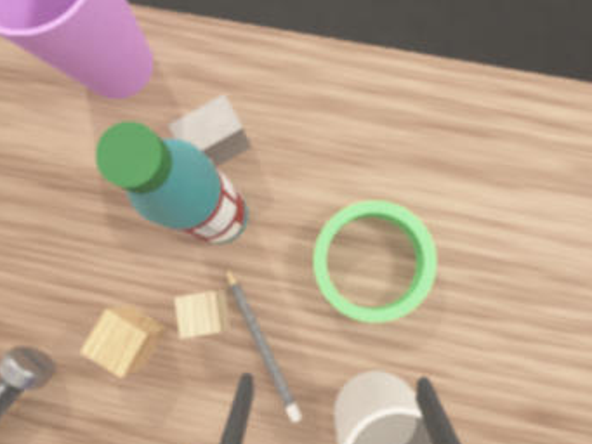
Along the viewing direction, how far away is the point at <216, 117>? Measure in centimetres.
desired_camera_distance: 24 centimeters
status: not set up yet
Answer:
The camera is separated from the point at <216, 117> by 29.7 cm.
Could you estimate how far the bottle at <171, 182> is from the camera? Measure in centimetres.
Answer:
The distance between the lens and the bottle at <171, 182> is 19.1 cm.
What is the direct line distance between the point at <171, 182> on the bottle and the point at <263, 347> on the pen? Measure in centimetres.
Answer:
Taking depth into account, the point at <171, 182> on the bottle and the point at <263, 347> on the pen are 16.6 cm apart.
